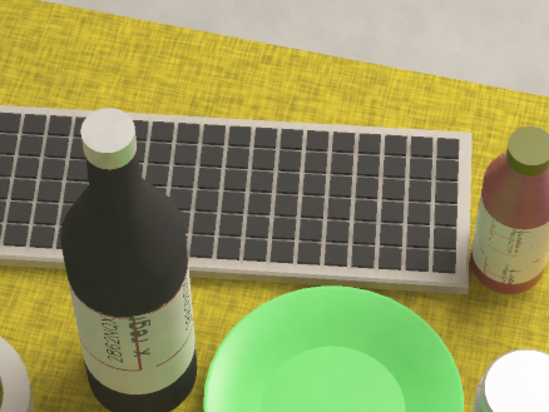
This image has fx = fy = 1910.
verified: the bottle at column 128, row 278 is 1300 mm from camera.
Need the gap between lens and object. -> 1300 mm
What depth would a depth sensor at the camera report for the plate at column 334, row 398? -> 1491 mm
